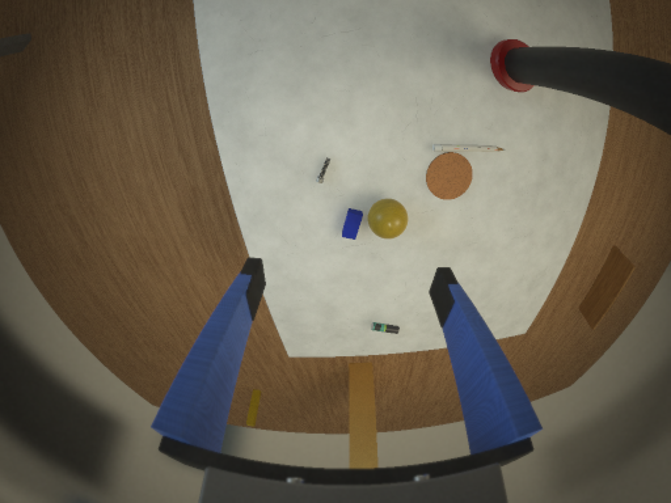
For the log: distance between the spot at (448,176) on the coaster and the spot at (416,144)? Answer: Approx. 3.1 in.
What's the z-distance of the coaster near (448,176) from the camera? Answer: Approx. 15.6 in.
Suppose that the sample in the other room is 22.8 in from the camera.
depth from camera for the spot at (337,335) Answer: Approx. 26.2 in.
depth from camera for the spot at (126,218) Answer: Approx. 50.7 in.
